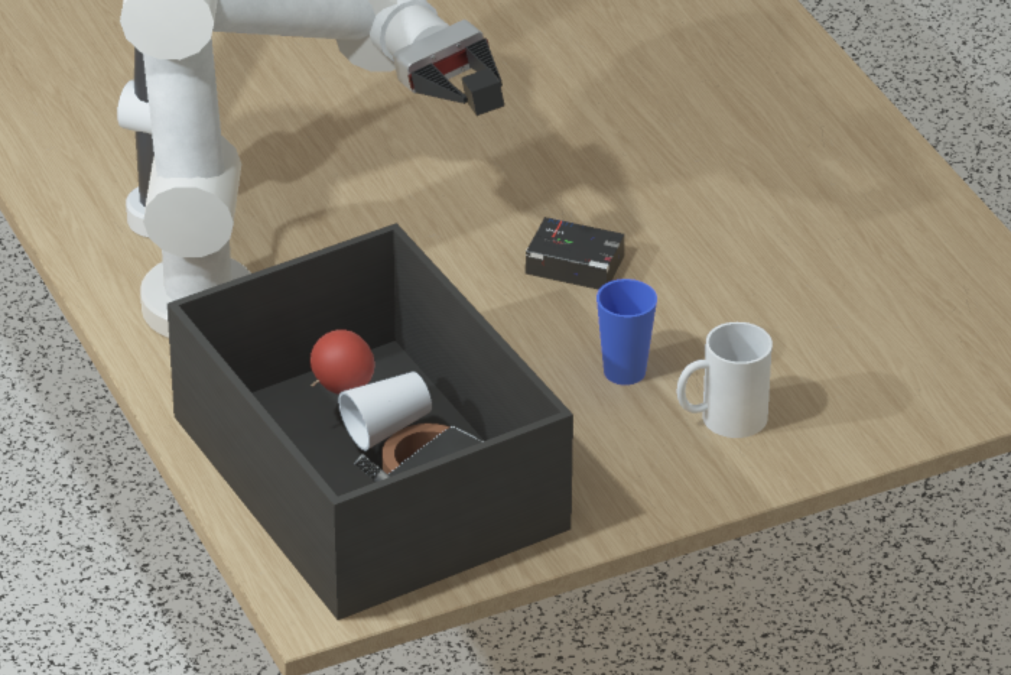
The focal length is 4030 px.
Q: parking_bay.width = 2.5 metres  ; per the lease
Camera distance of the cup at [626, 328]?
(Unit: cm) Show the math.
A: Real span ≈ 12.3 cm
Opposite edges: (626, 279), (626, 383)
Span in pixels = 383 - 279 = 104 px
Depth = focal length · real span / span in pixels = 4030 · 12.3 / 104 = 476.6 cm
